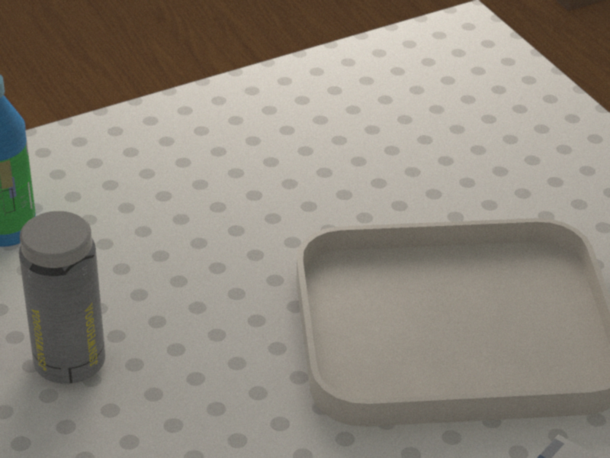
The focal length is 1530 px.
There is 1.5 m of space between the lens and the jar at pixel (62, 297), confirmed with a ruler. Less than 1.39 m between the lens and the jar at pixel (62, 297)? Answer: no
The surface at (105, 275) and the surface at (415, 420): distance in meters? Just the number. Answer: 0.4
